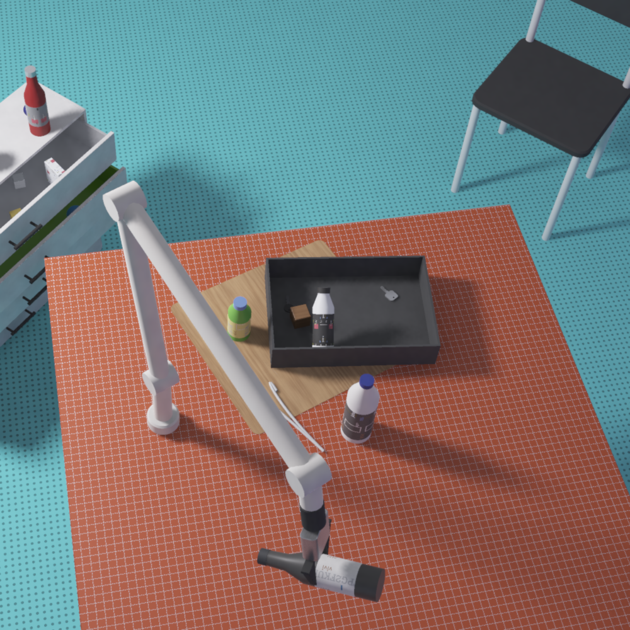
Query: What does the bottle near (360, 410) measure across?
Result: roughly 0.06 metres
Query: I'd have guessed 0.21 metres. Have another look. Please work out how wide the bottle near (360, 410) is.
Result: roughly 0.06 metres
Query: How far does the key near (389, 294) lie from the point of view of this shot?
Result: roughly 2.66 metres
